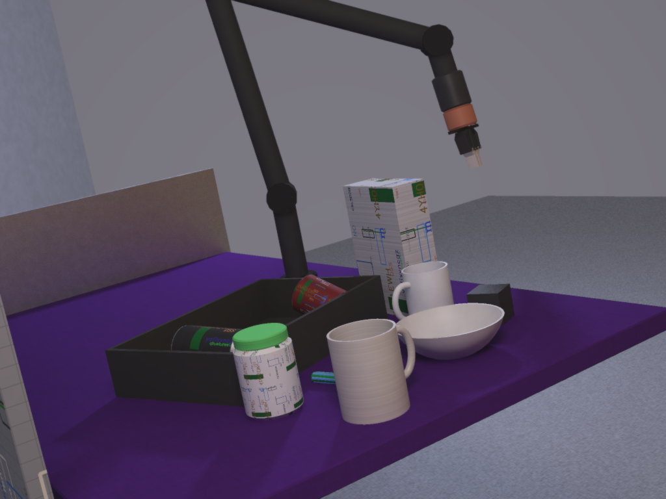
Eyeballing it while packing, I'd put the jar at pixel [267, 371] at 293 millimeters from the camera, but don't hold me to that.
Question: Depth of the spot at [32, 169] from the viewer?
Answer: About 5356 millimeters from the camera.

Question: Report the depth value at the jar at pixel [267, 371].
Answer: Maybe 1106 millimeters.

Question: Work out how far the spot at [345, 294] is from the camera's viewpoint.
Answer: Estimated at 1392 millimeters.

